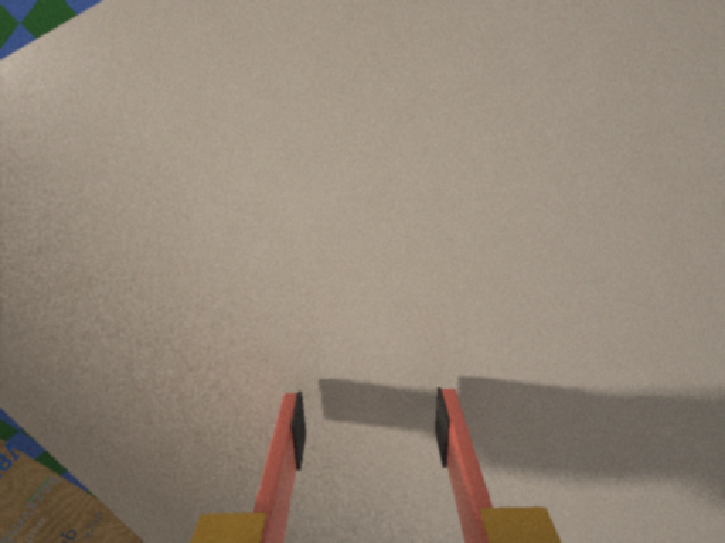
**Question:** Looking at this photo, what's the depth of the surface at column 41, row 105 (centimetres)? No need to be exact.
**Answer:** about 10 cm

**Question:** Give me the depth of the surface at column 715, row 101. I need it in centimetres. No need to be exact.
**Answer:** about 9 cm

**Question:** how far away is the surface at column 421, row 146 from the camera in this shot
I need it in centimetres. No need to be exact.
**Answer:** about 10 cm

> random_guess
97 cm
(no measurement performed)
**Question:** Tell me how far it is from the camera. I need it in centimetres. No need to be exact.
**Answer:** about 10 cm

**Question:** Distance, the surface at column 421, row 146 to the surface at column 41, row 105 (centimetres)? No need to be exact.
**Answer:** about 9 cm

